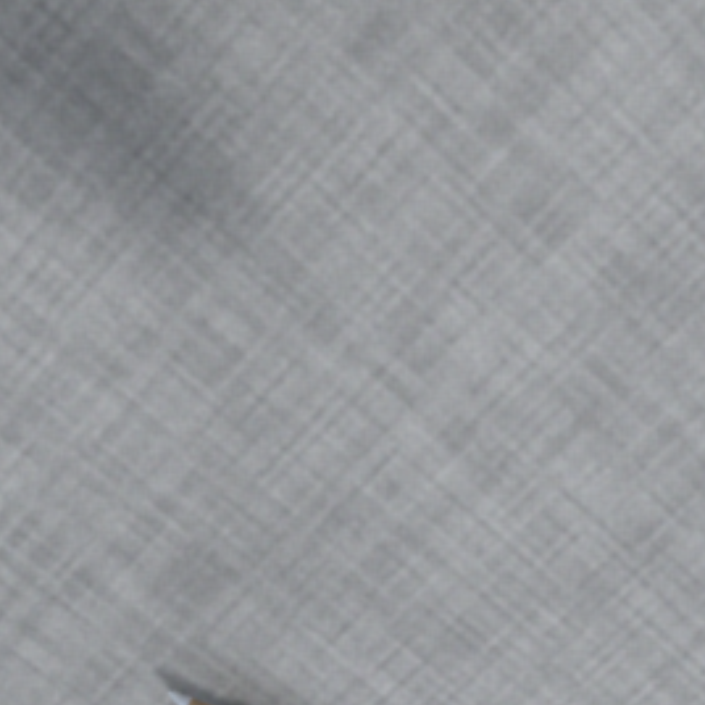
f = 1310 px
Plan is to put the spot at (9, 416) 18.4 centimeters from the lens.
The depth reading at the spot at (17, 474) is 19.5 centimeters.
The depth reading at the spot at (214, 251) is 18.4 centimeters.
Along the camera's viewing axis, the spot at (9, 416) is 19.3 centimeters out.
